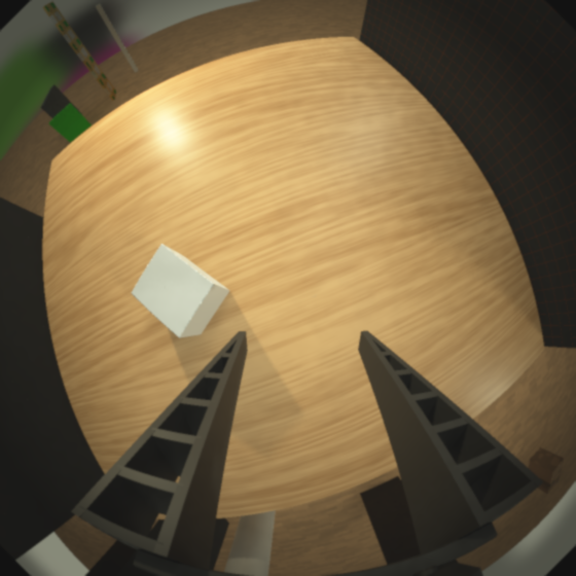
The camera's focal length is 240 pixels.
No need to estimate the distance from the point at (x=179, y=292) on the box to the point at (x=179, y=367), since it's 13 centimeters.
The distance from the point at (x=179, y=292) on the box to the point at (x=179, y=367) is 13 centimeters.
